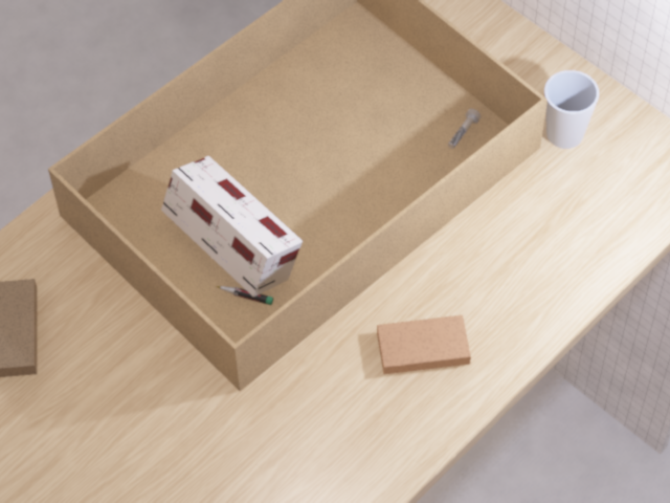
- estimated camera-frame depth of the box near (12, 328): 8.3 feet
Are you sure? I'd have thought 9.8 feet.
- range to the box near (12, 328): 8.3 feet
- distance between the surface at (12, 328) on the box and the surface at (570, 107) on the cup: 2.9 feet
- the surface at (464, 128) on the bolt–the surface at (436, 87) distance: 0.3 feet
